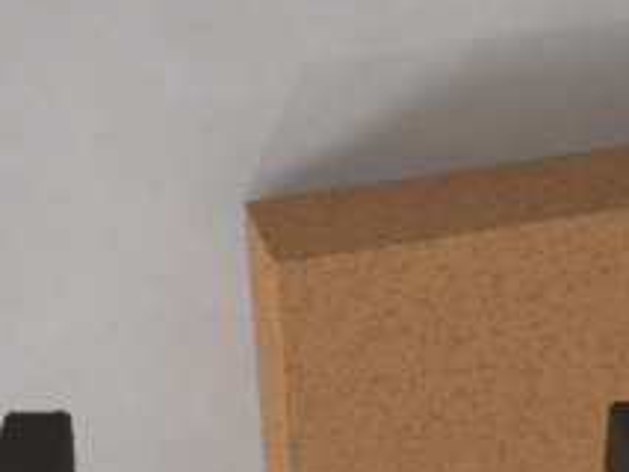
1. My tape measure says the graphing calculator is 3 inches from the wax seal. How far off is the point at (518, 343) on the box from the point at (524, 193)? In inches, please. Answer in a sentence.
The 3D distance between the point at (518, 343) on the box and the point at (524, 193) comes to 1.3 inches.
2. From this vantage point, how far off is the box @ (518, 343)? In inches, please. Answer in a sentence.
The z-distance from the camera to the box @ (518, 343) is 12.6 inches.
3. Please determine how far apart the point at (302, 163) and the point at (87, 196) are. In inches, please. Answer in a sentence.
Going straight from the point at (302, 163) to the point at (87, 196) covers 1.9 inches.
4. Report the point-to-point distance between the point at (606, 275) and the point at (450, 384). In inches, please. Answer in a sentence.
Measured in 3D, the distance from the point at (606, 275) to the point at (450, 384) is 1.6 inches.
